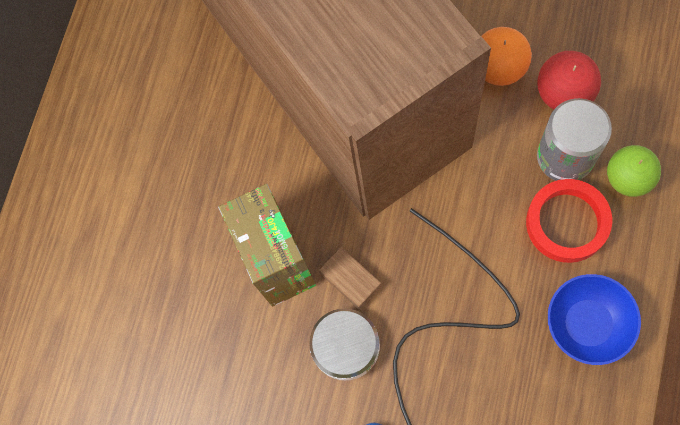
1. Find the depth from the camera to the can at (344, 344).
~111.1 centimeters
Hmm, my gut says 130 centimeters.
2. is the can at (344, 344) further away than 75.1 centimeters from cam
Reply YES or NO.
YES
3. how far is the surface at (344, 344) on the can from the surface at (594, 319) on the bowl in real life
~30.9 centimeters
